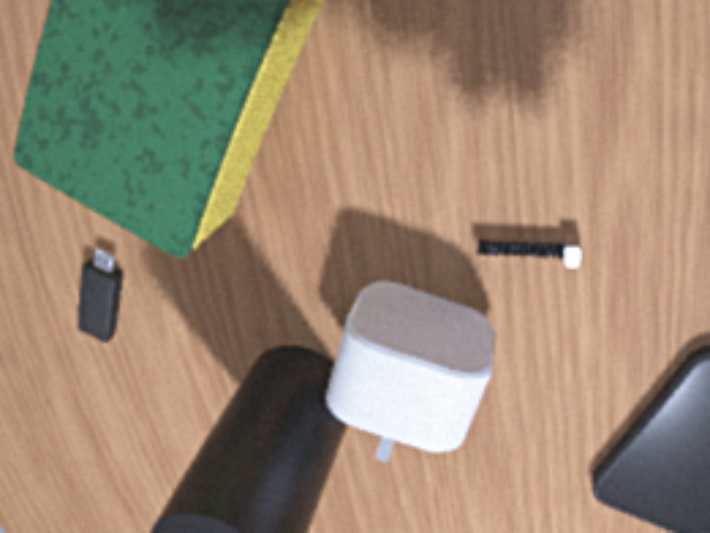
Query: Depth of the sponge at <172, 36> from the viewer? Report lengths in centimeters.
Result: Depth: 16.9cm.
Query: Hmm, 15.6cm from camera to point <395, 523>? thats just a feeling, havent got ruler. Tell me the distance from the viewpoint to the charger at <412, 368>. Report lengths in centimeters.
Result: About 18.7cm.
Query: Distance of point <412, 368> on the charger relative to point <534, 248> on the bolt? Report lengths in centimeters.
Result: roughly 5.2cm
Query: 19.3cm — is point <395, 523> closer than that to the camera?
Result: No.
